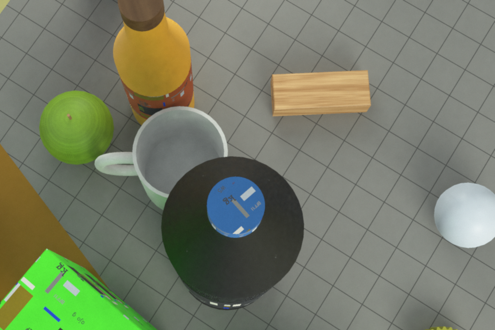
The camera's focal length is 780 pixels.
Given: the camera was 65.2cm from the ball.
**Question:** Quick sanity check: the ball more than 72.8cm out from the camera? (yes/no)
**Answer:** no

